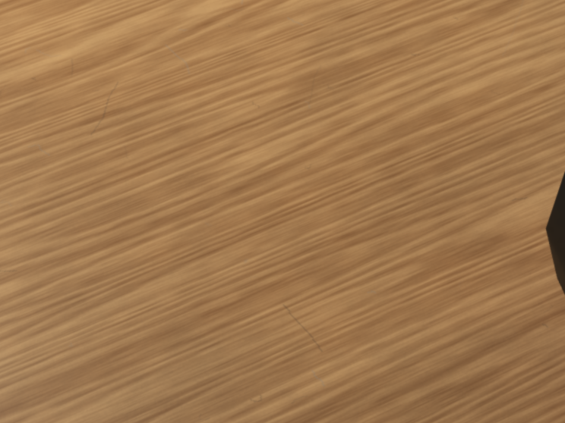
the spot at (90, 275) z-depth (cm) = 73
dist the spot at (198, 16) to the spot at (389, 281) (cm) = 19
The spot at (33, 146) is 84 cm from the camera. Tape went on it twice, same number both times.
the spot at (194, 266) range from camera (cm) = 78
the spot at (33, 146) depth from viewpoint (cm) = 84
